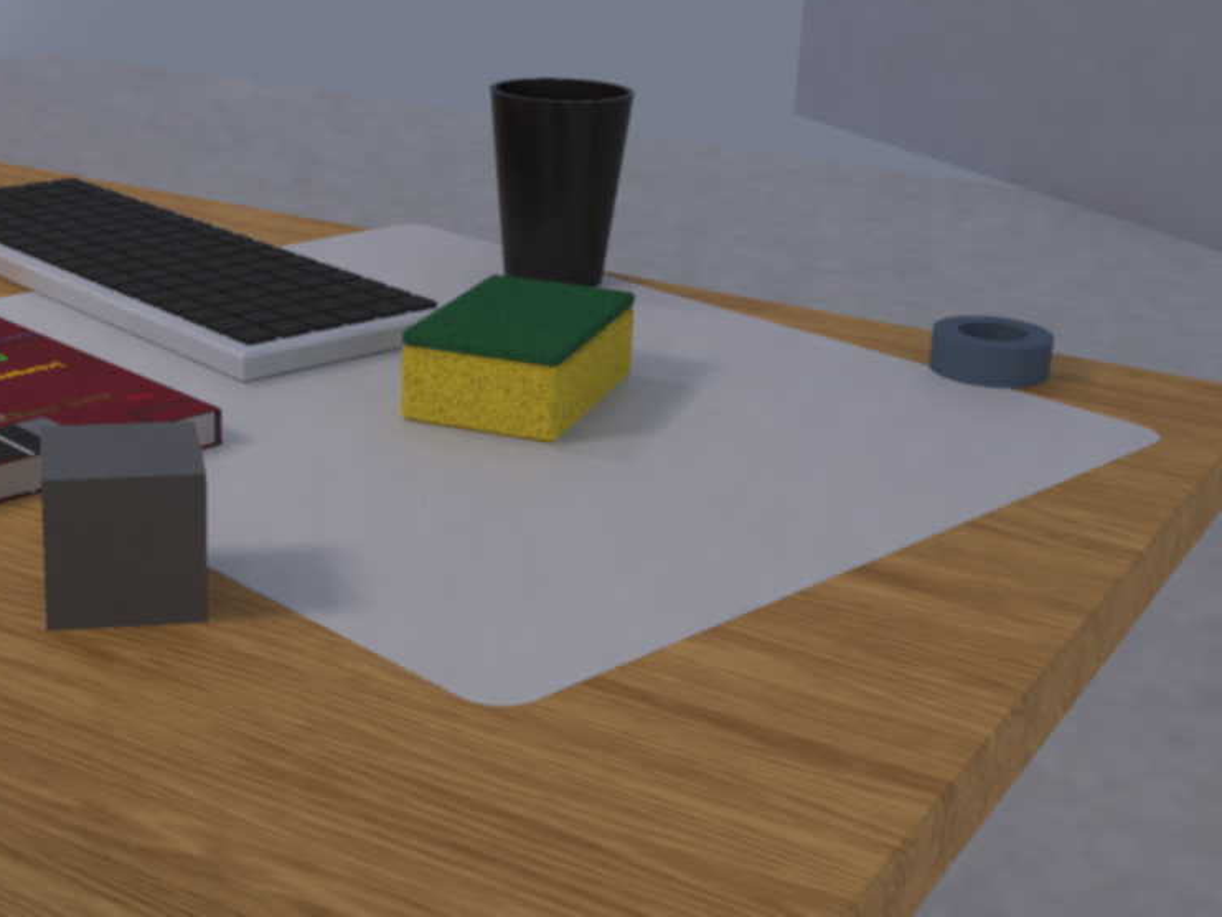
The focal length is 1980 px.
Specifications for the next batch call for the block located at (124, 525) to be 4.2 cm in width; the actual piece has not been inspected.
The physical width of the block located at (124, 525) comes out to 5 cm.
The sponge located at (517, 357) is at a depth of 80.5 cm.
